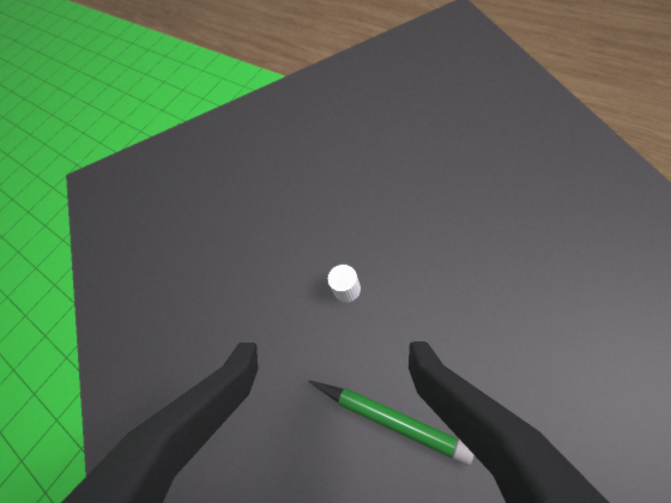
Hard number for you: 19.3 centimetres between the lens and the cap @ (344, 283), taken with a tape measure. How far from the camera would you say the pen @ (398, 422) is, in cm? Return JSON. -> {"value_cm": 16.6}
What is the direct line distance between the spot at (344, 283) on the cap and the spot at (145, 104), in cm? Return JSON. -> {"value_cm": 23.4}
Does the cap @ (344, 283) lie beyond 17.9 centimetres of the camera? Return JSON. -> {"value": true}
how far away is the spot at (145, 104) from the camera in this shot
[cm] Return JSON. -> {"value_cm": 31.3}
